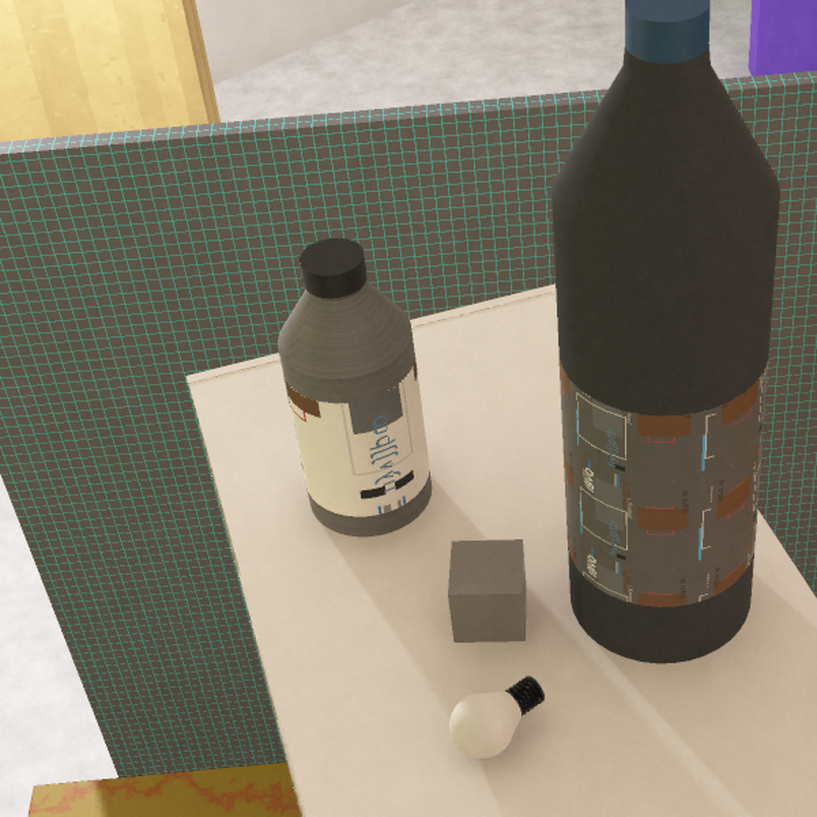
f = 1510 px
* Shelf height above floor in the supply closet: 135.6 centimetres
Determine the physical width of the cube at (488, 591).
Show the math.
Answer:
Depth ~ 69.7 cm
Edges: (448, 590), (526, 590)
Span in pixels = 526 - 448 = 78 px
Actual span = depth * span in pixels / focal length = 69.7 * 78 / 1510 = 3.6 cm
